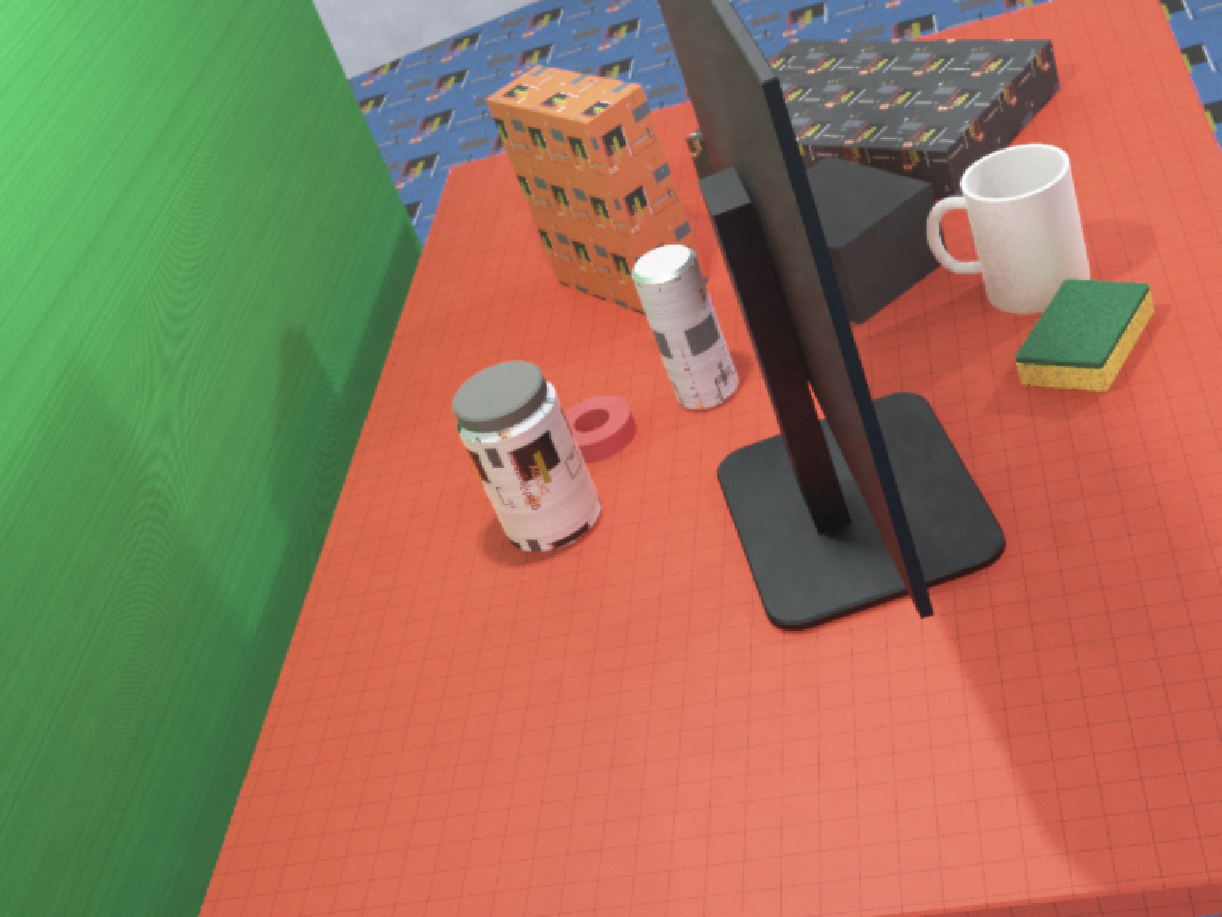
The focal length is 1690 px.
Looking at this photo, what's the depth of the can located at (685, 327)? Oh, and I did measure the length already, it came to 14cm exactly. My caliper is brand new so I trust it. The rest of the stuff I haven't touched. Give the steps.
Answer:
Physical span = 14.0 cm (from the question)
Opposite edges: (657, 248), (712, 407)
Span in the image = sqrt((712 - 657)^2 + (407 - 248)^2) = 168 px
Distance from the camera = focal length * physical span / span in the image = 1690 * 14.0 / 168 = 140.8 cm
